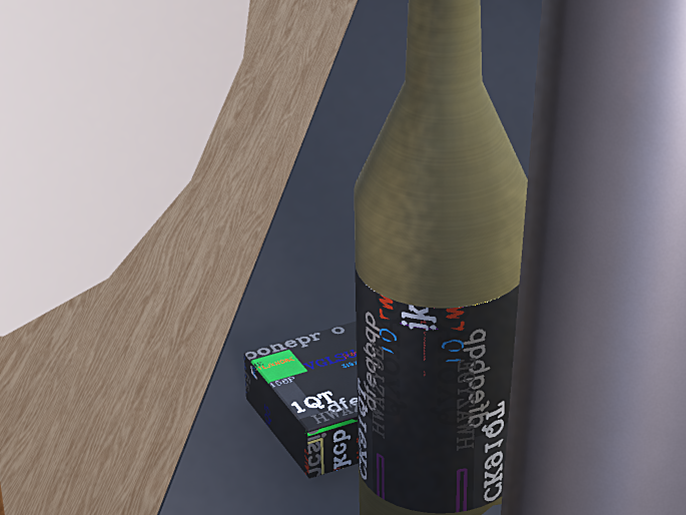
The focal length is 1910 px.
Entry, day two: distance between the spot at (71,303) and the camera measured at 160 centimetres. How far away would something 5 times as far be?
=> 800 centimetres
